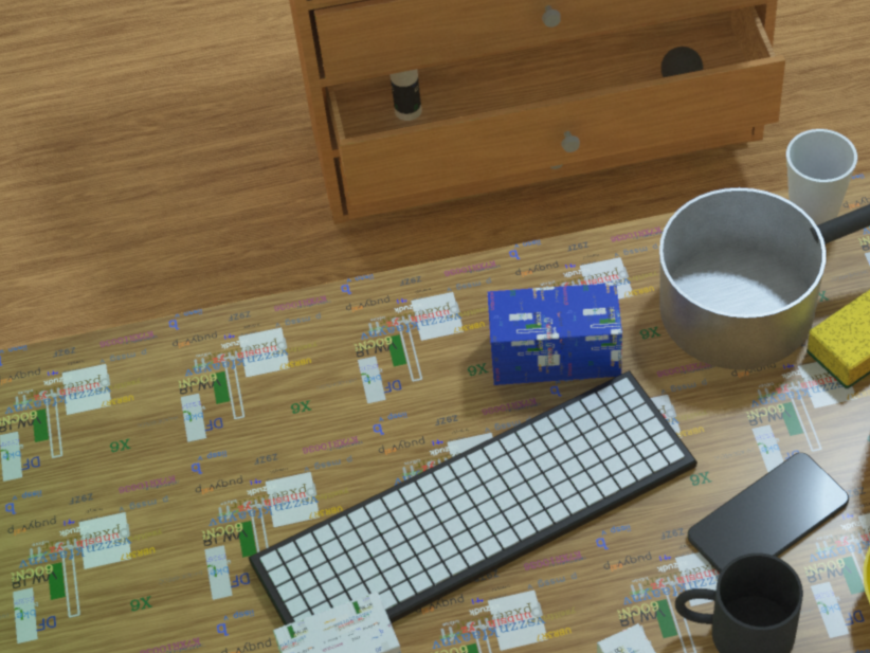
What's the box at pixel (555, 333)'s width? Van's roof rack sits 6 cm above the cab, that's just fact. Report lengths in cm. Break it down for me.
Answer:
Distance: about 189.1 cm
Opposite edges: (490, 338), (622, 329)
Apparent span = sqrt((622 - 490)^2 + (338 - 329)^2) = 132 px
Focal length: about 1870 px
Physical span = distance * apparent span / focal length = 189.1 * 132 / 1870 = 13.3 cm
